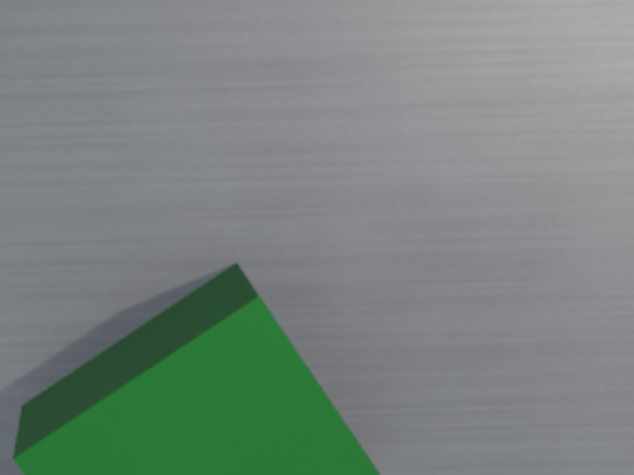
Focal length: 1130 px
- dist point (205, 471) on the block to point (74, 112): 64 millimeters.
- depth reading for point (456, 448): 214 millimeters.
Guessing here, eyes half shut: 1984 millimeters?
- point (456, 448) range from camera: 214 millimeters.
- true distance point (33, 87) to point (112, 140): 16 millimeters.
